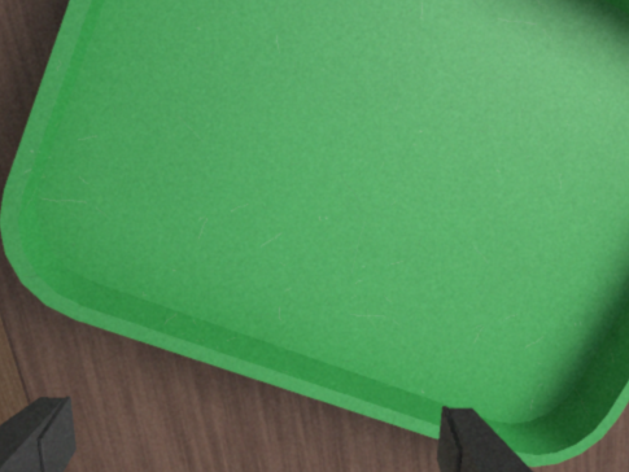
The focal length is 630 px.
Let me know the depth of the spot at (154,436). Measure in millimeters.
265 mm

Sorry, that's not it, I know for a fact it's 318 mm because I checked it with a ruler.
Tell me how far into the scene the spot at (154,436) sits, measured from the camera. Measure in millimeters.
318 mm

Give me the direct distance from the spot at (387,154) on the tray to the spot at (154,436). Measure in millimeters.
183 mm

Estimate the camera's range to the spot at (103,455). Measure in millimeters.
316 mm

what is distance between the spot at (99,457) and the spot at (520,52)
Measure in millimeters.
284 mm

